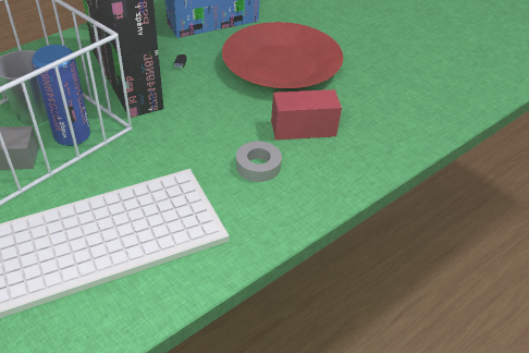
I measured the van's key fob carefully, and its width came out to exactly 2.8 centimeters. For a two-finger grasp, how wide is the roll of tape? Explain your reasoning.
Distance from the camera ≈ 77.6 cm
Opposite edges: (236, 161), (281, 161)
Span in pixels = 281 - 236 = 45 px
Focal length ≈ 580 px
Physical span = distance from the camera × span in pixels / focal length = 77.6 × 45 / 580 = 6.0 cm
